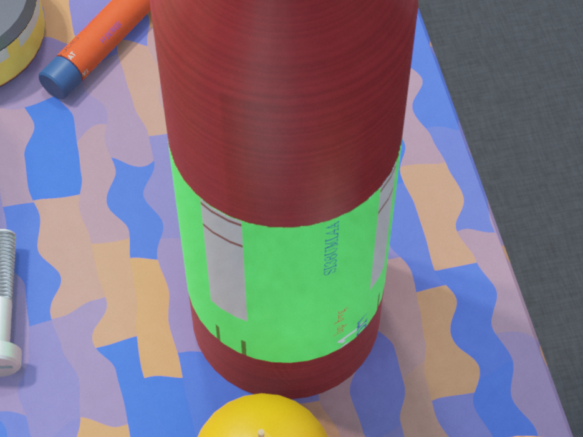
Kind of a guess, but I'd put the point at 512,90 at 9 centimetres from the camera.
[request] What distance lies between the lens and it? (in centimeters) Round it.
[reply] 172 centimetres.
